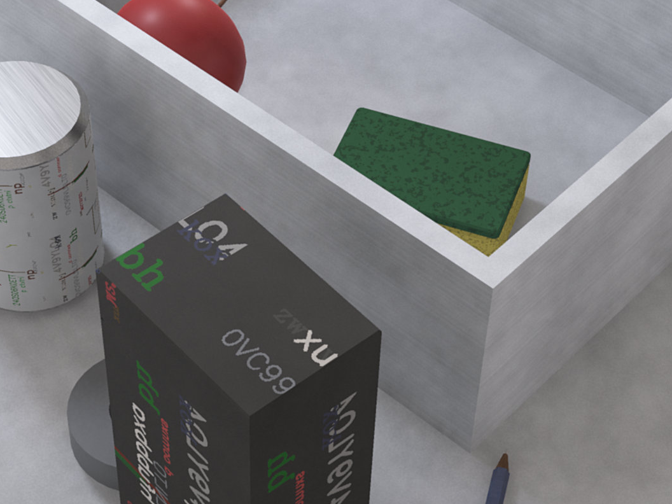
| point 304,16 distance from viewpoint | 106.4 centimeters. |
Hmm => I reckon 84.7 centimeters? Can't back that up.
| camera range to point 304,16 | 106.4 centimeters. |
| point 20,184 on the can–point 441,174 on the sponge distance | 22.2 centimeters. |
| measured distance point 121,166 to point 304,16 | 18.2 centimeters. |
